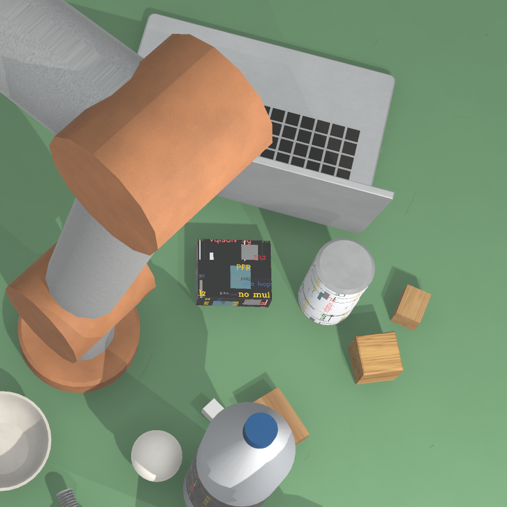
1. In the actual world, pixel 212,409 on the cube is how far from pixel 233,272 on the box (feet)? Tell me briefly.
The distance is about 0.5 ft.
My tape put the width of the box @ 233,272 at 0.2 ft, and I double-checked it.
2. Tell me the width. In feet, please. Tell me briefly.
0.2 ft
